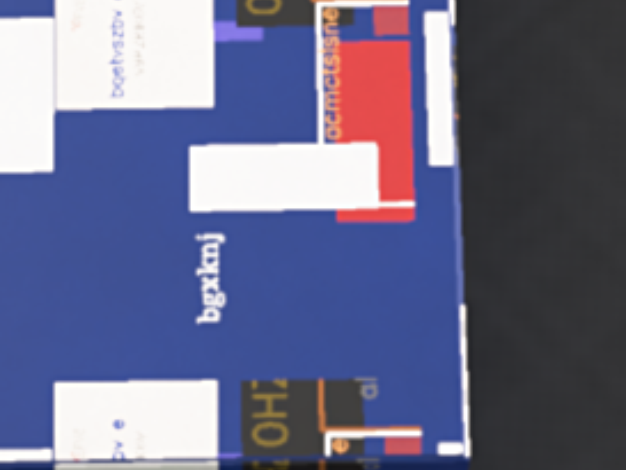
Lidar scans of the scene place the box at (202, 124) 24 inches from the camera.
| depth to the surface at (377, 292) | 23.6 inches |
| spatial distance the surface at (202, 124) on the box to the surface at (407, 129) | 1 inch |
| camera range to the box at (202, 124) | 24 inches |
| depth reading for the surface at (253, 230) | 23.8 inches |
